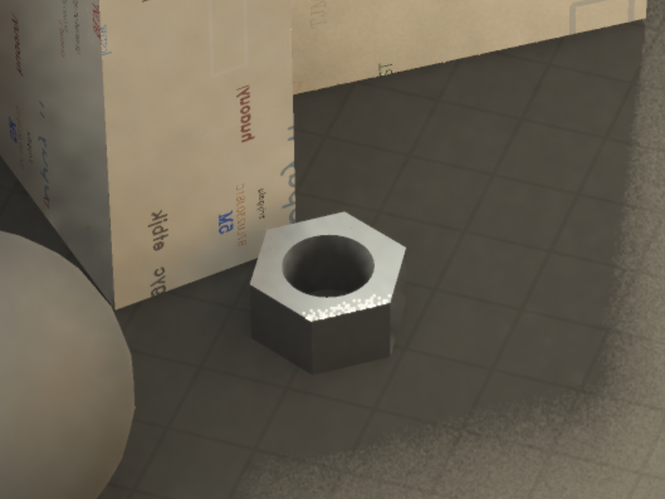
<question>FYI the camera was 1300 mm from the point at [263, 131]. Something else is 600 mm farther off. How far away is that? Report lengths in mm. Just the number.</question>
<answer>1900</answer>
